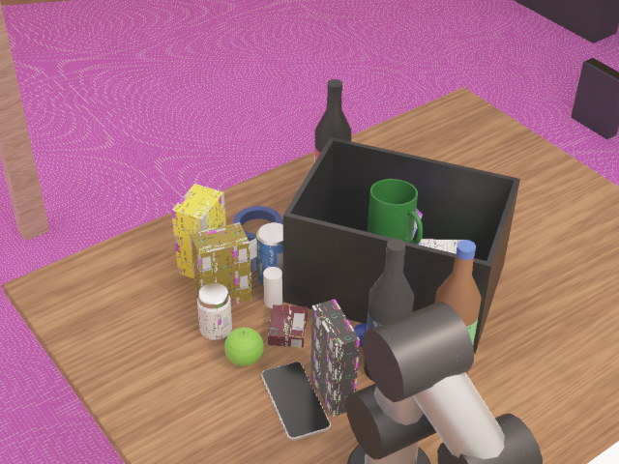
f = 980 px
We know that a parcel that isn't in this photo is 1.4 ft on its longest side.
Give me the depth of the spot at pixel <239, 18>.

13.8 ft

